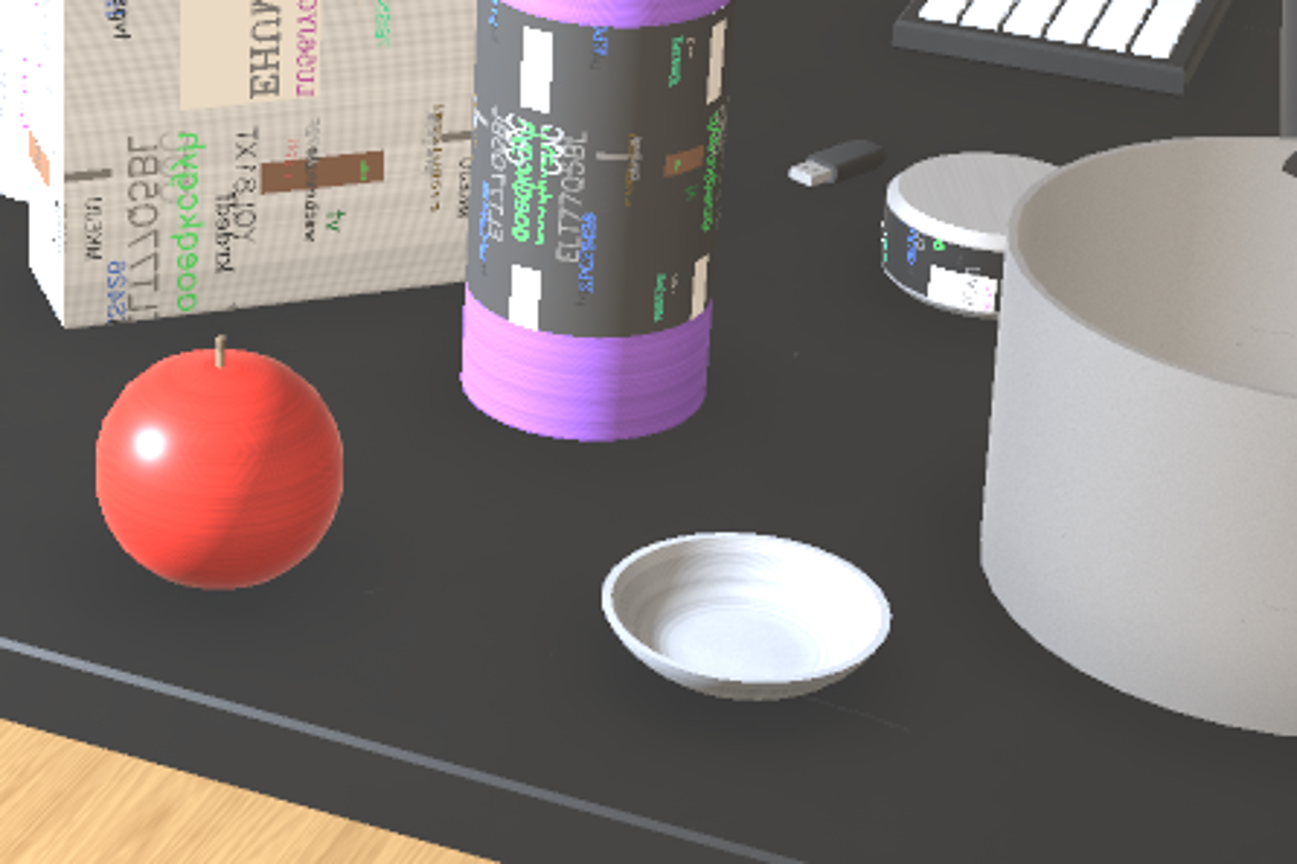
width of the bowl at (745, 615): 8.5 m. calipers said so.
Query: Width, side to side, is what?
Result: It looks closer to 0.087 m, so I'd double-check that 8.5 m.
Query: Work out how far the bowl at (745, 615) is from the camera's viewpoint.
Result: 1.12 m
